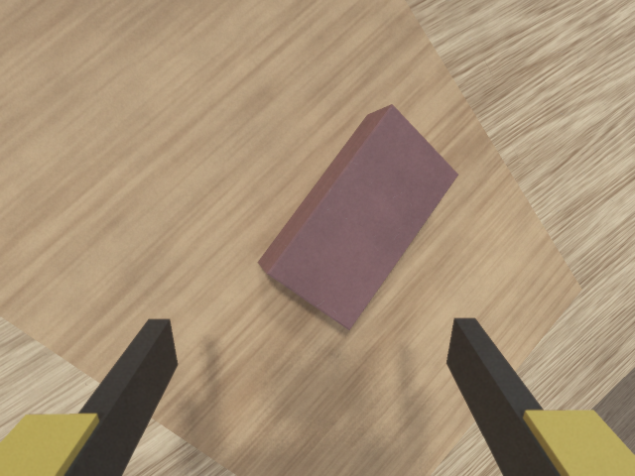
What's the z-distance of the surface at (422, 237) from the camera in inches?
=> 9.5 inches
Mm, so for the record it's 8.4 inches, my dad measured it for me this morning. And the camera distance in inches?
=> 8.4 inches
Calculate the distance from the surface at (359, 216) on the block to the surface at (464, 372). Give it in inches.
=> 3.2 inches
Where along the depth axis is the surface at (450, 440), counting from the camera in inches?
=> 9.6 inches
